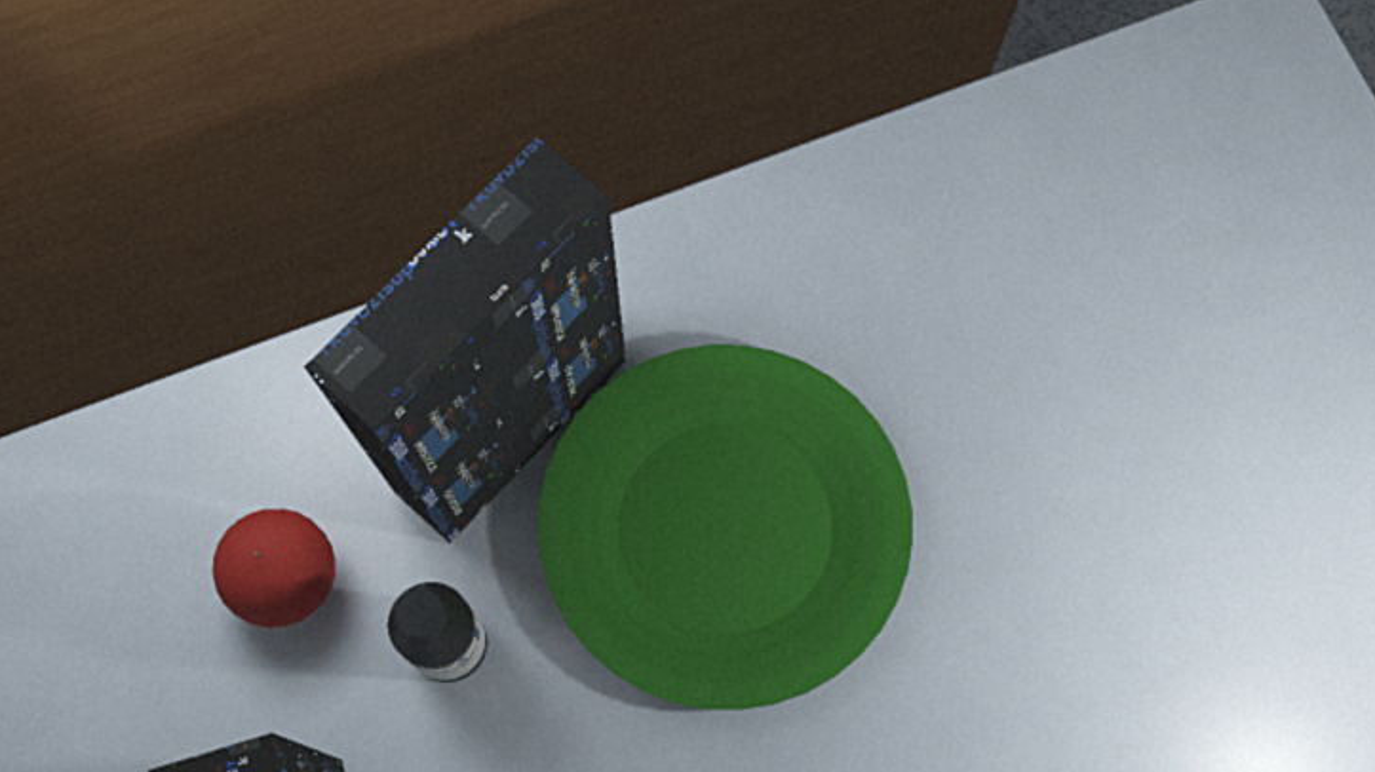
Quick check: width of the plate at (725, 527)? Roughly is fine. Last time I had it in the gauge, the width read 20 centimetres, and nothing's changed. 20 centimetres.
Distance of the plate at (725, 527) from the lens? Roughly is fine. 85 centimetres.
